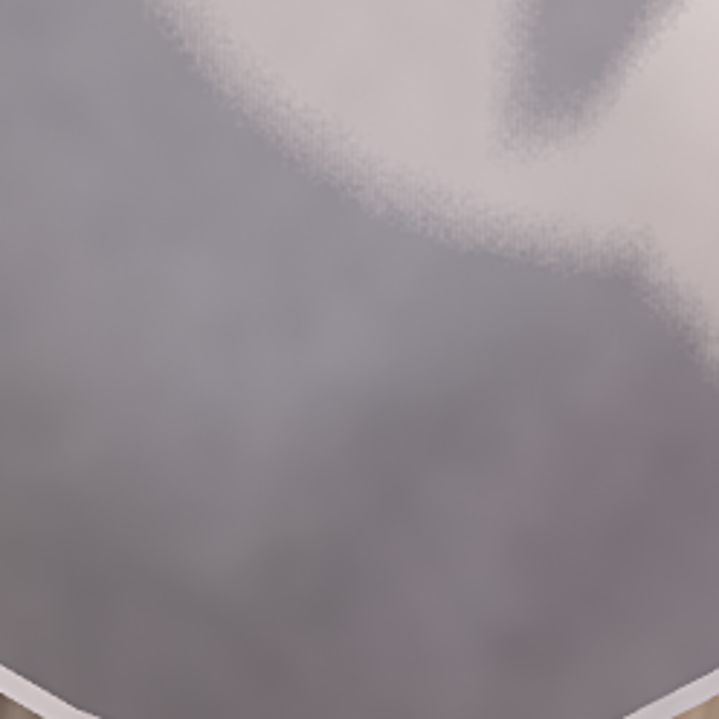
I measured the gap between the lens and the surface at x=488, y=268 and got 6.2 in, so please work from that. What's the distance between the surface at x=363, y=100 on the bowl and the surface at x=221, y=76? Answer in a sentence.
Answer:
The direct distance between the surface at x=363, y=100 on the bowl and the surface at x=221, y=76 works out to 0.6 in.
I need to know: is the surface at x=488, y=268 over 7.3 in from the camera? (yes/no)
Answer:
No.
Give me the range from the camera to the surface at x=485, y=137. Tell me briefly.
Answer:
The surface at x=485, y=137 sits 6.1 in from the camera.
